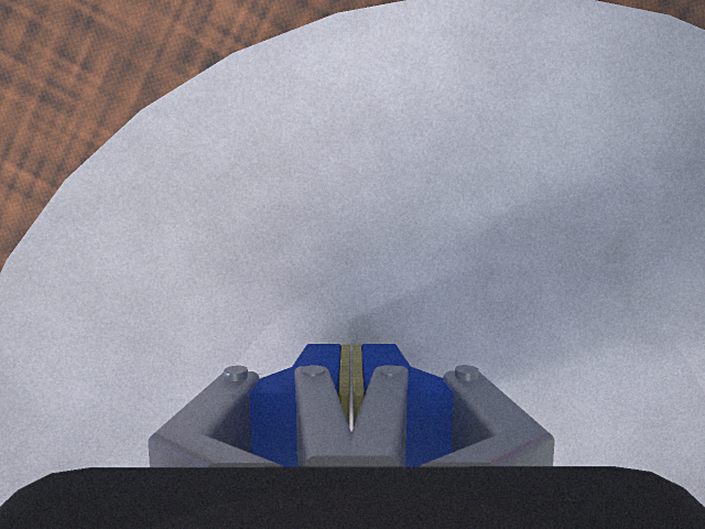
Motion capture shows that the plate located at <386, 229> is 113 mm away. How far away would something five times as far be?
565 mm
